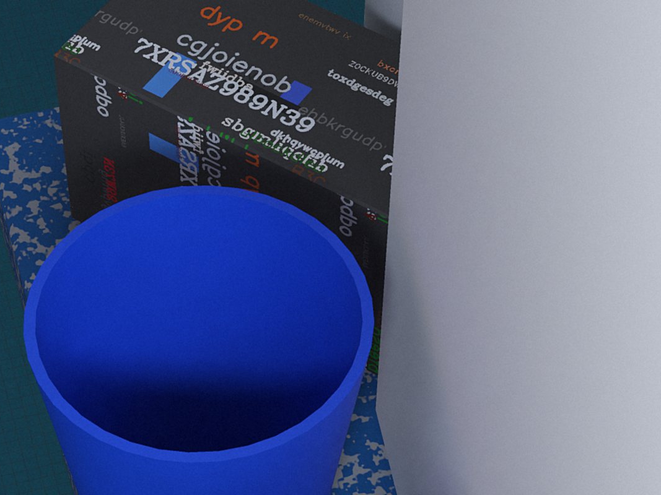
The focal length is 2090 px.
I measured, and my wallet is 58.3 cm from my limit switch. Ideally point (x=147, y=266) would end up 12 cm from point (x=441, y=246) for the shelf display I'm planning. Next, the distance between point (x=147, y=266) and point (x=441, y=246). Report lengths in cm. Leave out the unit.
10.4
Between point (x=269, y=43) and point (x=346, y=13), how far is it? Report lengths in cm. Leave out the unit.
117.6
